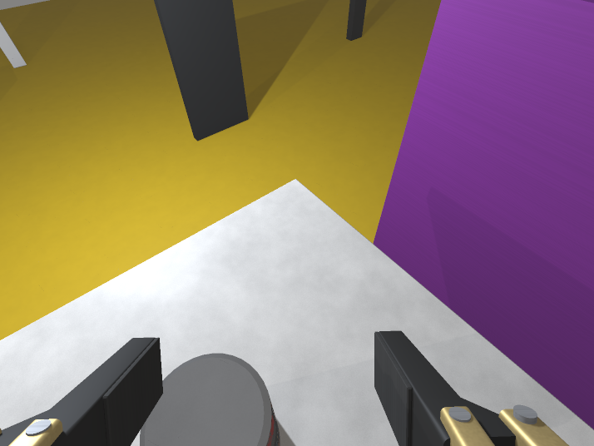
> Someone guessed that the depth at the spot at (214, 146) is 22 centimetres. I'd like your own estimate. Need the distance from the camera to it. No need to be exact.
about 174 centimetres
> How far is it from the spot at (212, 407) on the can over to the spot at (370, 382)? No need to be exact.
about 16 centimetres
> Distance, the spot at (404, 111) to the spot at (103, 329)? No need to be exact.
about 197 centimetres
